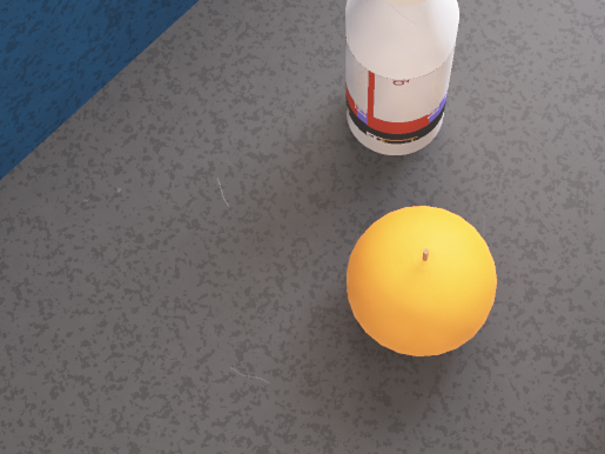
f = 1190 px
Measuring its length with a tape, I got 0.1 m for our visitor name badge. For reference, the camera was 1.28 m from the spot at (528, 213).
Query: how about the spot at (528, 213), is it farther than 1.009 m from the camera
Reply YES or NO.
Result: YES
